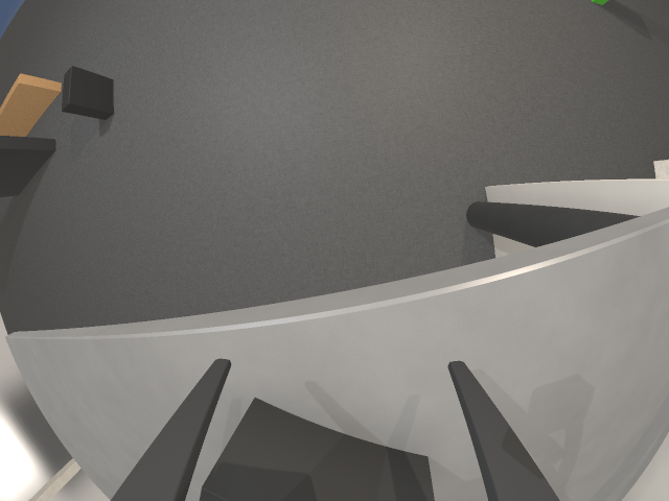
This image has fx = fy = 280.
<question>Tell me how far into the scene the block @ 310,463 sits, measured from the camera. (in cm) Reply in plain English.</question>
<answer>Roughly 11.1 cm from the viewpoint.</answer>
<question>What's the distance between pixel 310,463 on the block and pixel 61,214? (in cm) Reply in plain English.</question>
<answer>191.9 cm</answer>
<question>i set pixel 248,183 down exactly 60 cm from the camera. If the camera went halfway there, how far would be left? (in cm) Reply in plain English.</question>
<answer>That comes to 30 cm.</answer>
